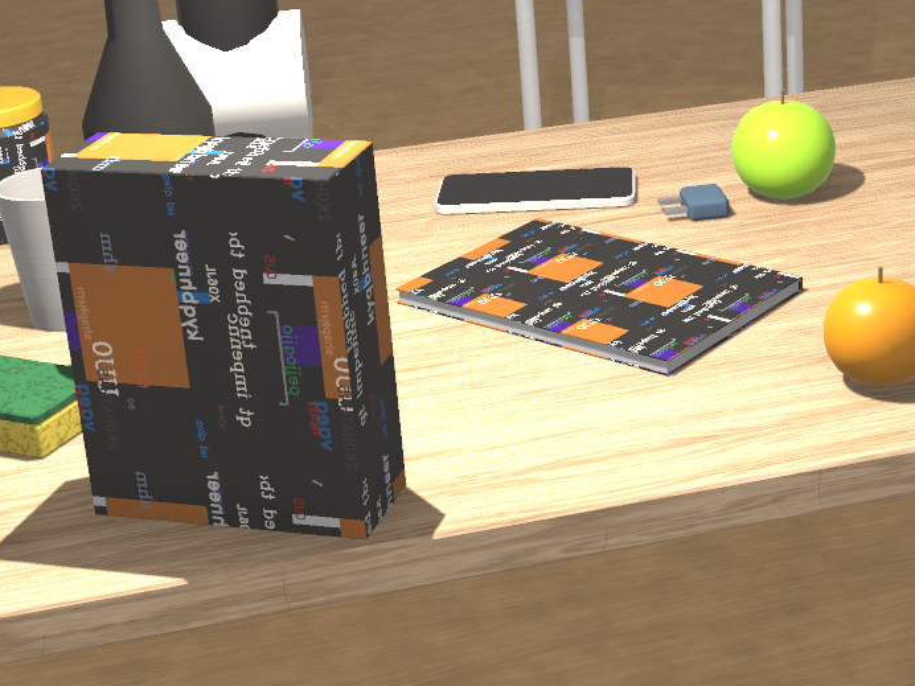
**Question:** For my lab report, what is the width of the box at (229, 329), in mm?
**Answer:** around 172 mm

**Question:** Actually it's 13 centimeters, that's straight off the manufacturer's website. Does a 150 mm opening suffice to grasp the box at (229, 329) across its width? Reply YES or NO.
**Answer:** YES

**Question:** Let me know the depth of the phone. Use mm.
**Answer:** around 1142 mm

